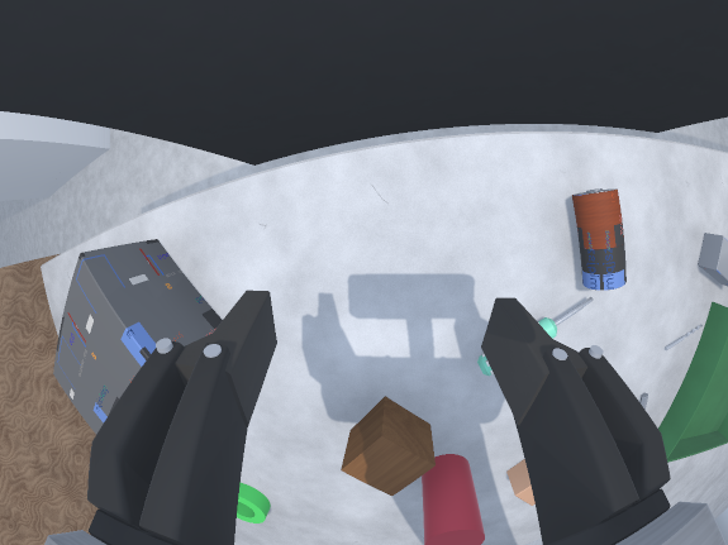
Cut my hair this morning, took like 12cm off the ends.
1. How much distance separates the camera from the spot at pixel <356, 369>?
20.4cm.
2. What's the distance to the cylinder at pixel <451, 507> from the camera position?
15.6cm.
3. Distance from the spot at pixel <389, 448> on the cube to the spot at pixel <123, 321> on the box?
17.6cm.
